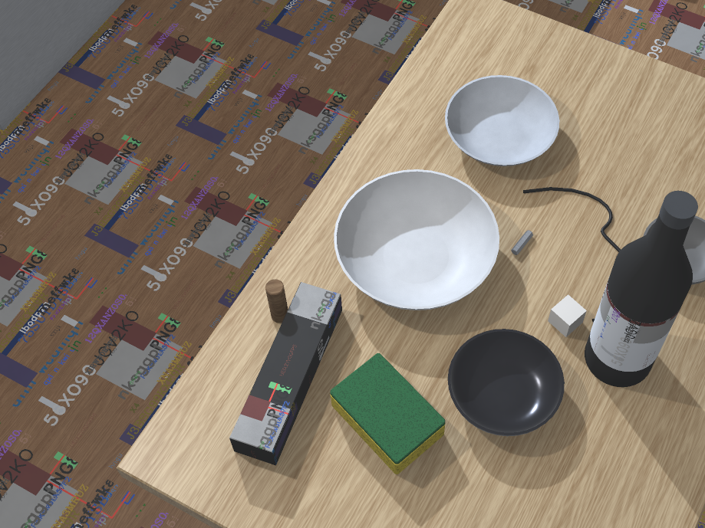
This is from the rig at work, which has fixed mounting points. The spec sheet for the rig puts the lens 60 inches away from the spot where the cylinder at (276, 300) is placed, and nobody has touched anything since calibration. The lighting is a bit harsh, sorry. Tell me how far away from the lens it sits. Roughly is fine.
60 inches.
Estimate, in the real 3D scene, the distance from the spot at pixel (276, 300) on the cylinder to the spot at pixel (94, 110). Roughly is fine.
74 inches.
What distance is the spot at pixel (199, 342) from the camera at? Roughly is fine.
109 inches.
